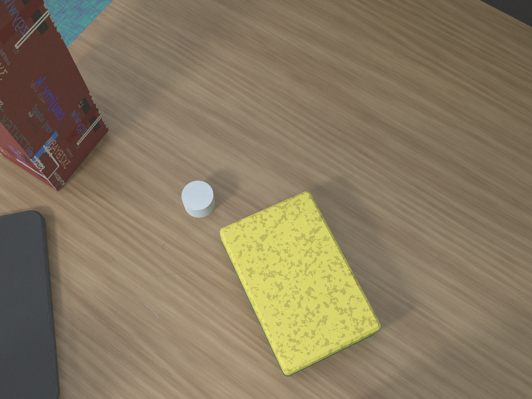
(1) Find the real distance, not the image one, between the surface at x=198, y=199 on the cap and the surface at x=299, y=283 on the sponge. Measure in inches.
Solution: 3.9 inches
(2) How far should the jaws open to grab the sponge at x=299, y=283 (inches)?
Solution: 2.9 inches
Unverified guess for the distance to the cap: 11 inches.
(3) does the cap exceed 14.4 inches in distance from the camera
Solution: yes
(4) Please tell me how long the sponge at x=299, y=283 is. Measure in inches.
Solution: 4.5 inches
